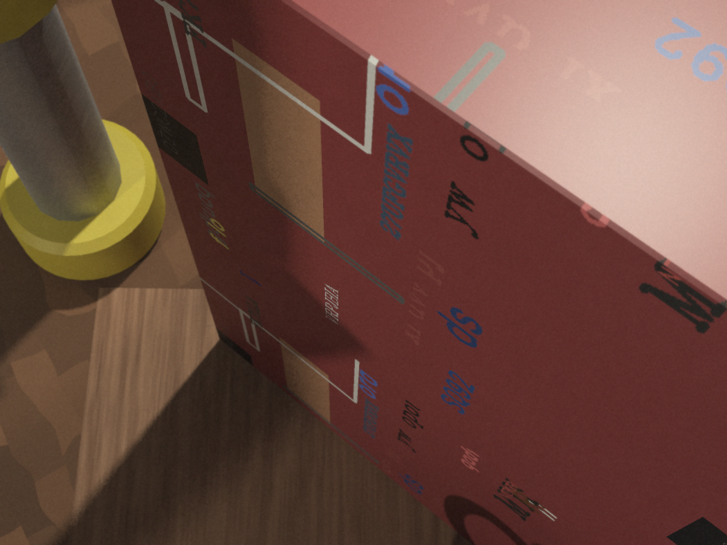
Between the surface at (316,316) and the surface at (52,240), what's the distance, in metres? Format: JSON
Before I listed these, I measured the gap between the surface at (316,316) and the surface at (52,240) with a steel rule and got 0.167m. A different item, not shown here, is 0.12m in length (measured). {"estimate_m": 0.167}
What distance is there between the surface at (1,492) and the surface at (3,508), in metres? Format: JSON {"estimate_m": 0.007}
